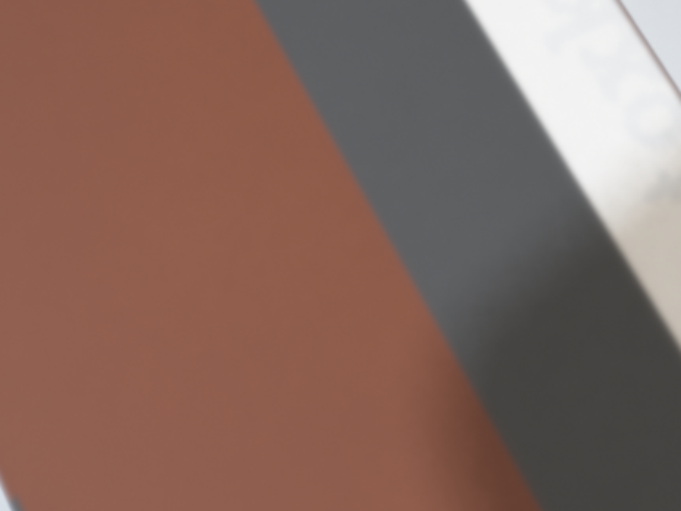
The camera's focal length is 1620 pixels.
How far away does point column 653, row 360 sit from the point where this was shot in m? 0.117m
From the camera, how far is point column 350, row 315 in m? 0.118m
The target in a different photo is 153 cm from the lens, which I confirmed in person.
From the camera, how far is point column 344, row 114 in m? 0.124m
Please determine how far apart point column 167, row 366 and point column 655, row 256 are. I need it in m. 0.037m
